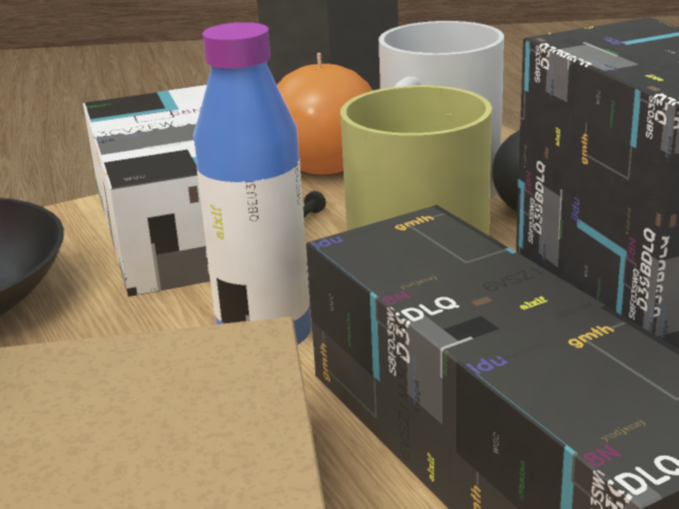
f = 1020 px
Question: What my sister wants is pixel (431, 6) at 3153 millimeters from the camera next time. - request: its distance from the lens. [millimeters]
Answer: 3849

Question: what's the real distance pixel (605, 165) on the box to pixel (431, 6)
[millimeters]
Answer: 3582

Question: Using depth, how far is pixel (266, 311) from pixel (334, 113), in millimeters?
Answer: 214

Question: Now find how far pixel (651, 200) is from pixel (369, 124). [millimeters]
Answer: 242

